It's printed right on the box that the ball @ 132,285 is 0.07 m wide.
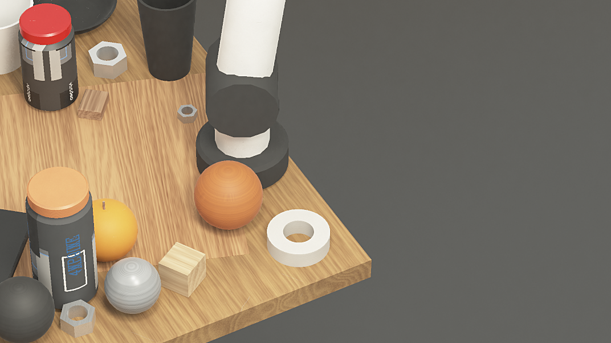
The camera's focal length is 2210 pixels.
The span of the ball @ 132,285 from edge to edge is 0.07 m.
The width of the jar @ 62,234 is 0.08 m.
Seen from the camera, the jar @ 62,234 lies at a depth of 2.71 m.
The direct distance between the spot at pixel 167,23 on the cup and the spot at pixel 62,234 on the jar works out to 0.45 m.
